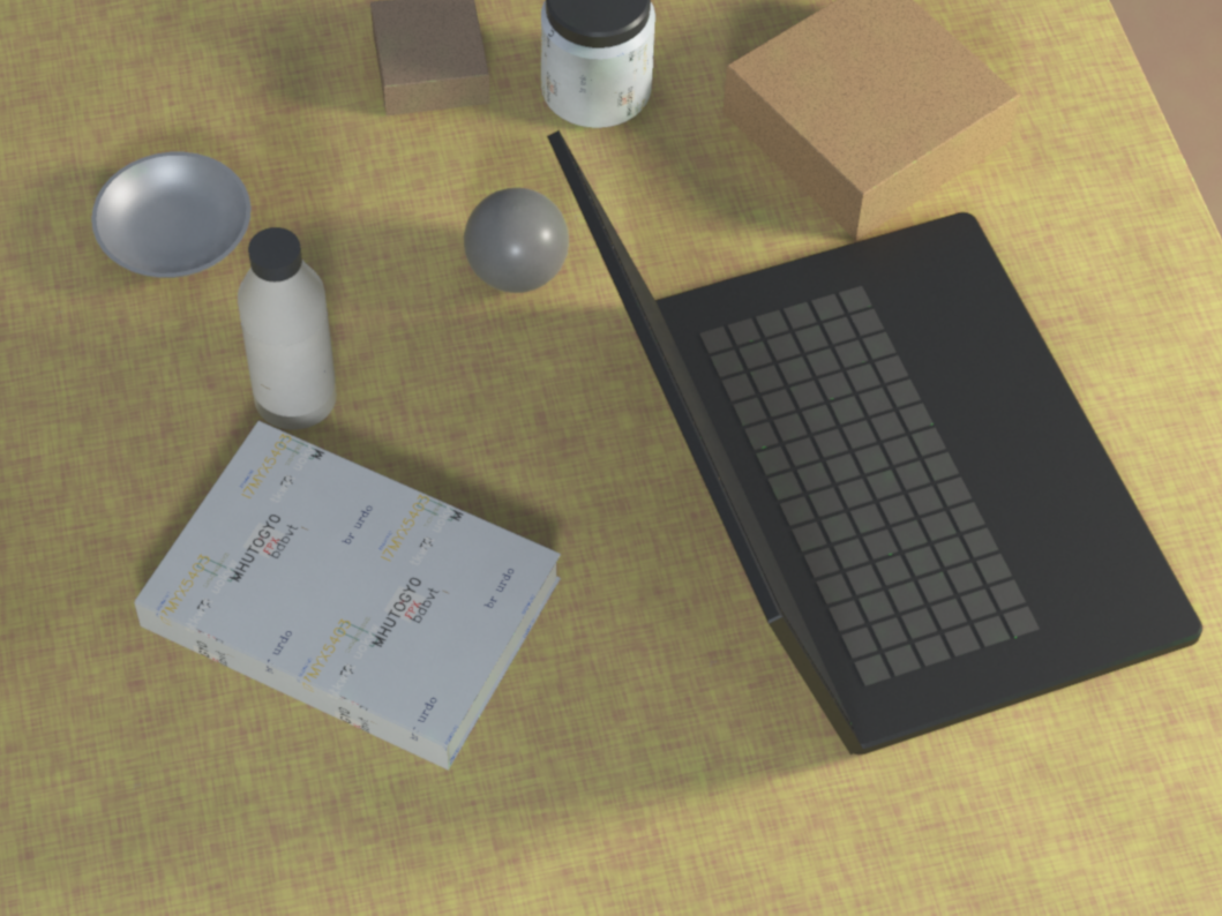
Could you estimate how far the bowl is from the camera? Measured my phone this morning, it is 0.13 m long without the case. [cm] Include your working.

Physical size: about 10.0 cm
Edges: (92, 215), (249, 215)
Apparent size = 249 - 92 = 157 px
Focal length: about 2630 px
Distance = focal length * physical size / apparent size = 2630 * 10.0 / 157 = 167.5 cm
